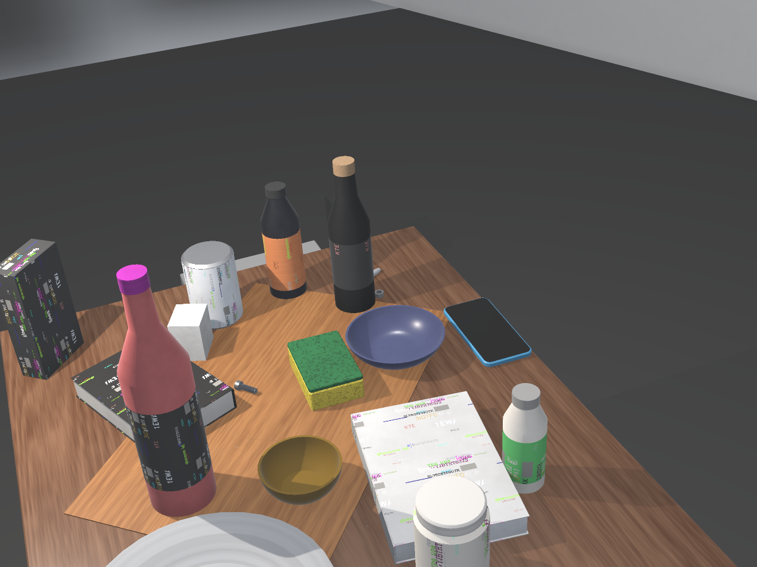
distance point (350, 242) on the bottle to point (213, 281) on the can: 19.9 centimeters
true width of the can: 7.1 centimeters
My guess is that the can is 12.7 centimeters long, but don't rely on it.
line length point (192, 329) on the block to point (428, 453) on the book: 38.8 centimeters
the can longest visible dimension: 12.6 centimeters
